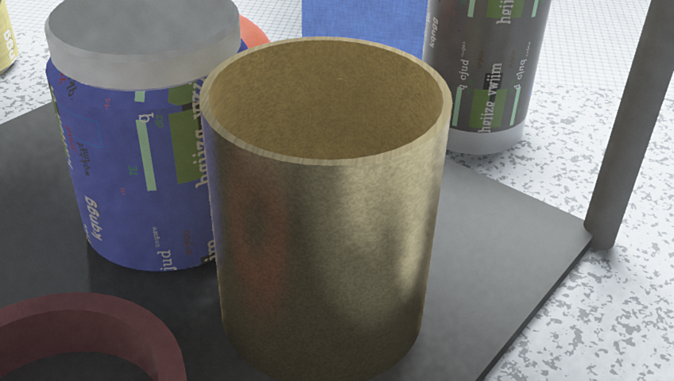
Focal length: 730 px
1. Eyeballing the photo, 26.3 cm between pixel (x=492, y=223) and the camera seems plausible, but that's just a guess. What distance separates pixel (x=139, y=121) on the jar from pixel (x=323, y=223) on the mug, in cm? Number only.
8.9
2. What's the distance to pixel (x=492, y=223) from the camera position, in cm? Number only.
36
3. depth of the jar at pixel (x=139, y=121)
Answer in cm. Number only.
27.2
